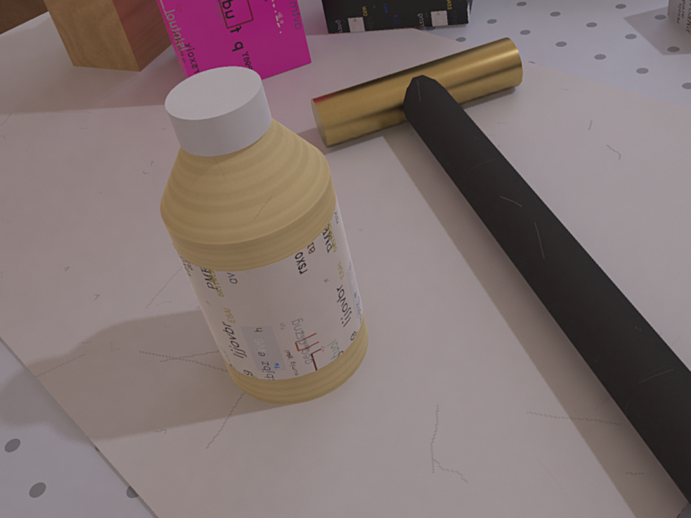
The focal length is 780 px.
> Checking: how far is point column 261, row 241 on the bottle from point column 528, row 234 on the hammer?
115 millimetres
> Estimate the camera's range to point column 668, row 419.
232 millimetres
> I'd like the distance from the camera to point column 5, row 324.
354 millimetres
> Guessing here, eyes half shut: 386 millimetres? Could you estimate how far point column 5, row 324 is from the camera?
354 millimetres
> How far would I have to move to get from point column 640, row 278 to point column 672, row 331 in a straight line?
29 millimetres
